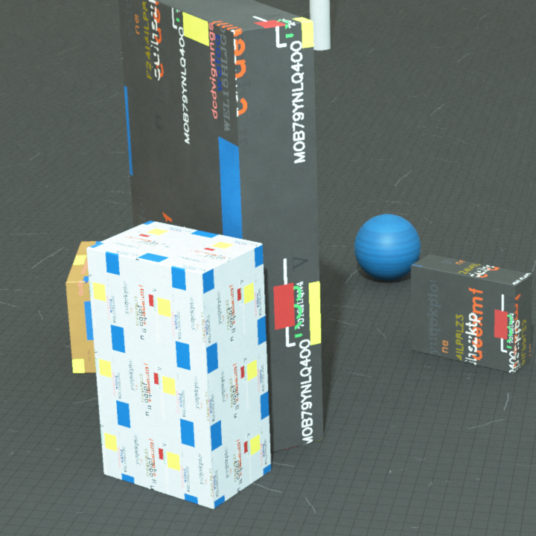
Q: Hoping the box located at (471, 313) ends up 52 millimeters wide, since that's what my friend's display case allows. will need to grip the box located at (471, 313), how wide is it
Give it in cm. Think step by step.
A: Distance ≈ 119.0 cm
Opposite edges: (411, 302), (530, 325)
Span in pixels = √((530 - 411)² + (325 - 302)²) = 121 px
Focal length ≈ 1590 px
Actual span = distance × span in pixels / focal length = 119.0 × 121 / 1590 = 9.1 cm
